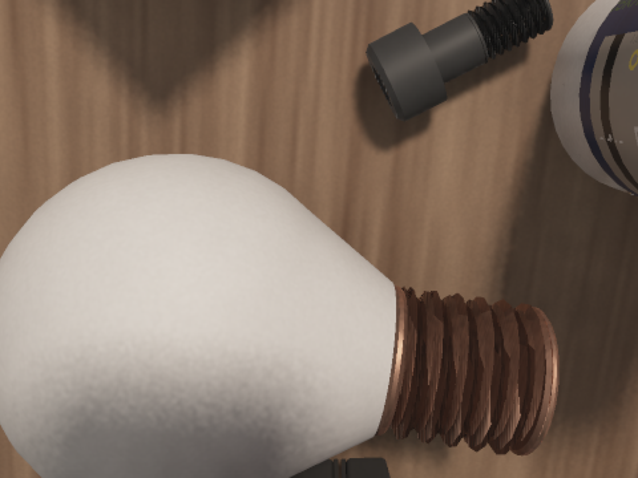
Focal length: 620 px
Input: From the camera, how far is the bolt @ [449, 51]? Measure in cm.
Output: About 10.7 centimeters
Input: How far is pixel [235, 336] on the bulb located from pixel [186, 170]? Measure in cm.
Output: About 2.6 centimeters
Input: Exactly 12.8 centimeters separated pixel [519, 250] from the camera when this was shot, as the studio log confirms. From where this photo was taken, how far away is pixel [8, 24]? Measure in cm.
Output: About 12 centimeters
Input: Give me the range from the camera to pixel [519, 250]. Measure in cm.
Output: 12.8 centimeters
